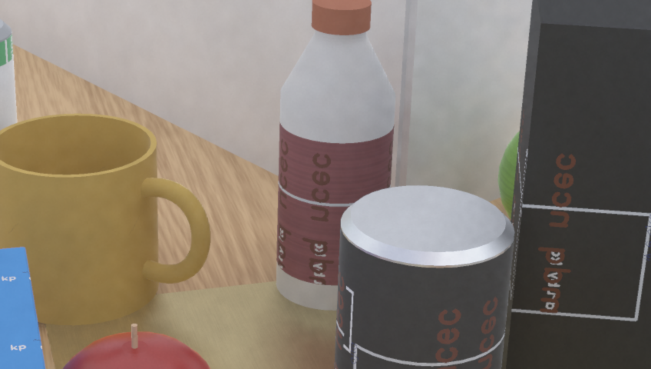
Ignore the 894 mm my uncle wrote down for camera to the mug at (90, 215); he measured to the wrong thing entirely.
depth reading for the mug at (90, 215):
691 mm
